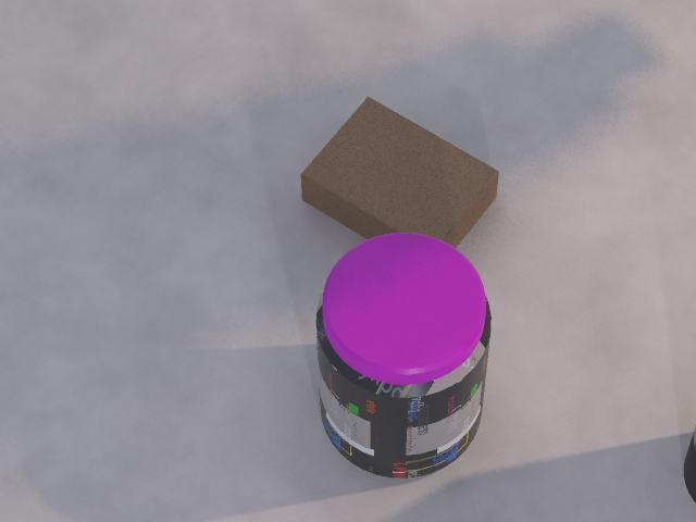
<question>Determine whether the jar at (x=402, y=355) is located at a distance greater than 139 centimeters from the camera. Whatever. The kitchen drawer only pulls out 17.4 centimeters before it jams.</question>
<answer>no</answer>
